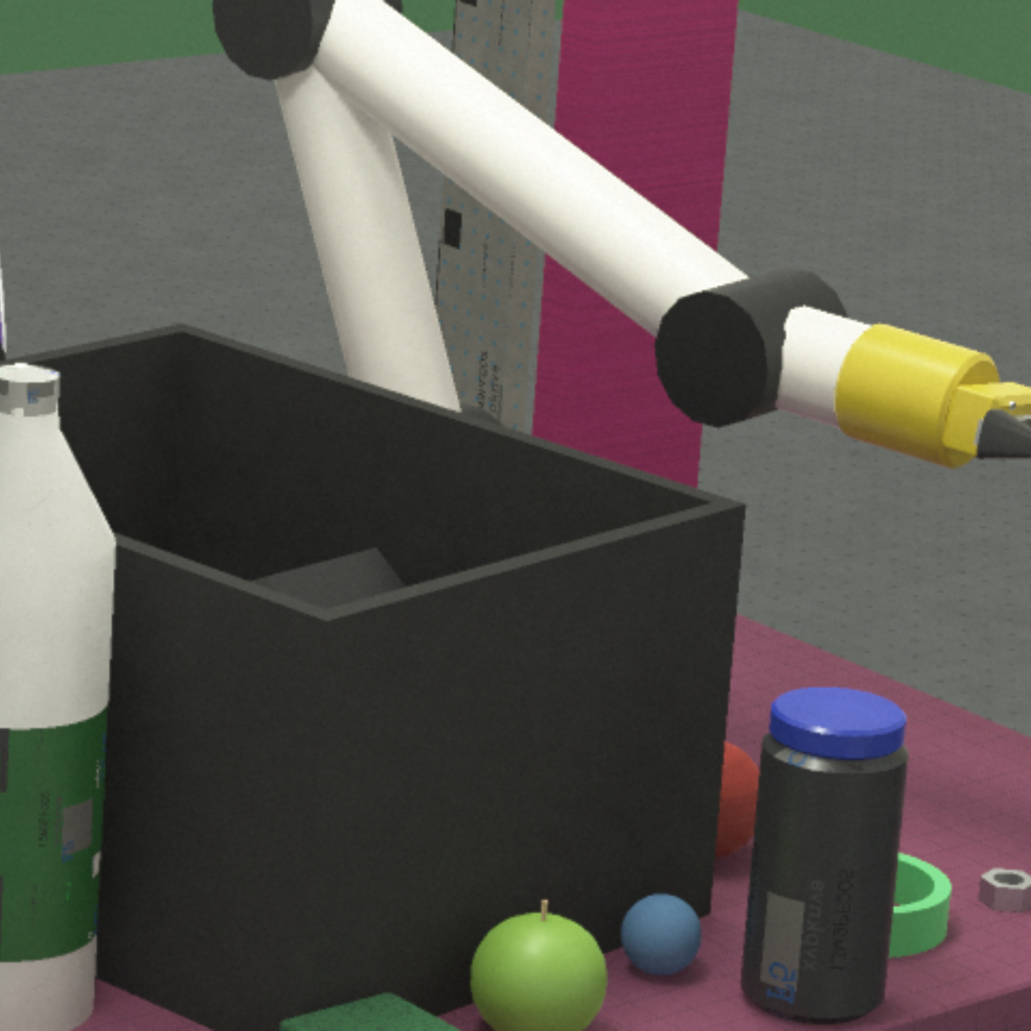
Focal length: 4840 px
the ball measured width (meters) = 0.04
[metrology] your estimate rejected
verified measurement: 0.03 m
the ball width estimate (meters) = 0.03
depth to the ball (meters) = 1.88
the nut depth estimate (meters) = 1.98
